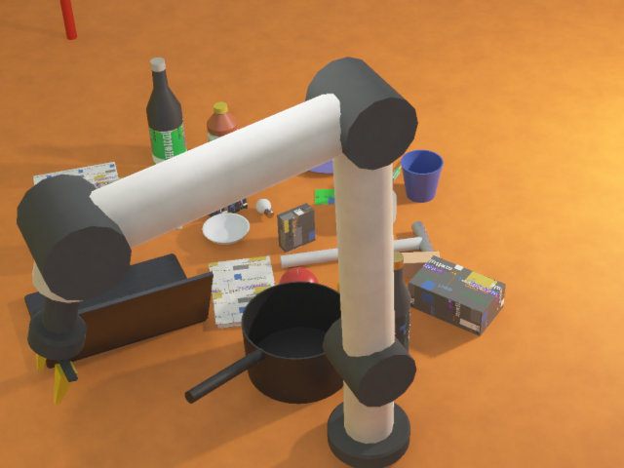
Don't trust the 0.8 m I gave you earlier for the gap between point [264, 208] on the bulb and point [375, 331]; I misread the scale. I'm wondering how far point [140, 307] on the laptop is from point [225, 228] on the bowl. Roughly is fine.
about 0.4 m
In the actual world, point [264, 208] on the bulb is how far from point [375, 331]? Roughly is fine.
about 0.7 m
